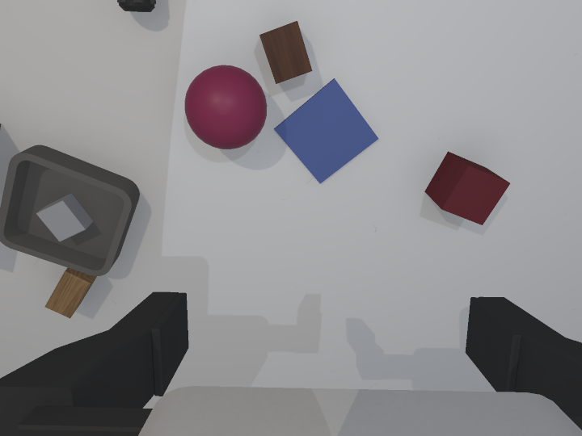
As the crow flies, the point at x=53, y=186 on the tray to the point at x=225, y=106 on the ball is 17.3 centimetres.
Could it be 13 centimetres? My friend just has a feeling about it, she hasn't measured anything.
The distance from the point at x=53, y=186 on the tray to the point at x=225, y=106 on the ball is 17.3 centimetres.
